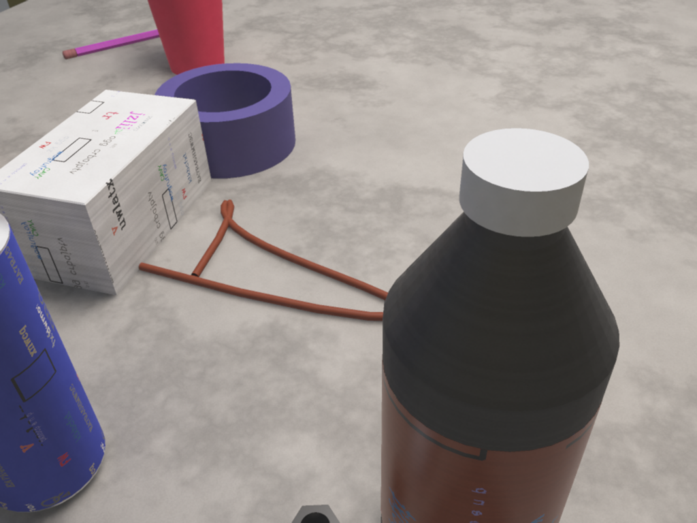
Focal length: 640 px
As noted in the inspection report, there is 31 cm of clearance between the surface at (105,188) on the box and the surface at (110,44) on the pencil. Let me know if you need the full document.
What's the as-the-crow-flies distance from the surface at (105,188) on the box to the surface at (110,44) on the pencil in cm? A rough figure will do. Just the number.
31

